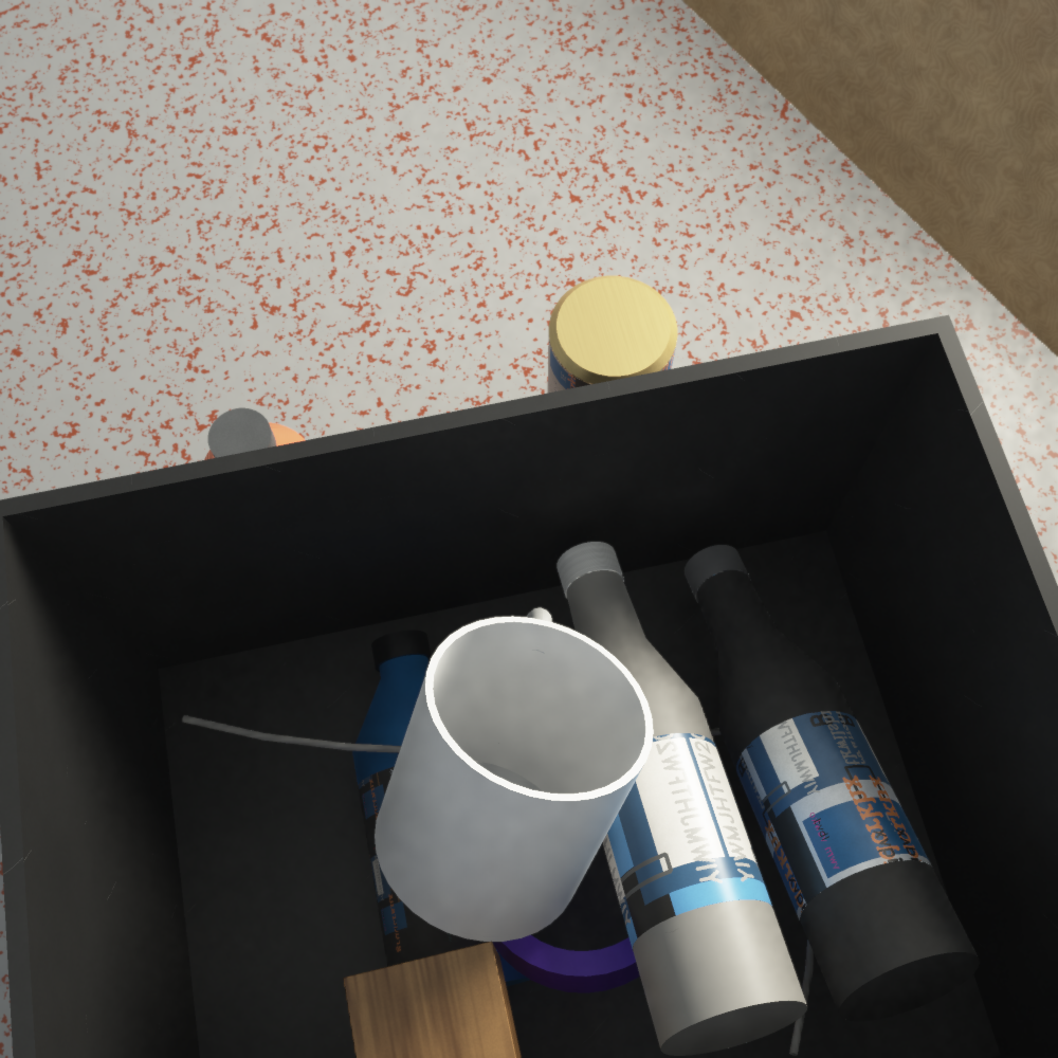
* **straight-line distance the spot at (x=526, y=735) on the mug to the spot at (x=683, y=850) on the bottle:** 3.6 inches
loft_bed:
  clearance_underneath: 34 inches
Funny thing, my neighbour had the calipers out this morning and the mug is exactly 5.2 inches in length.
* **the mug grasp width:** 3.4 inches
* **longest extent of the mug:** 5.2 inches
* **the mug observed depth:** 22.1 inches
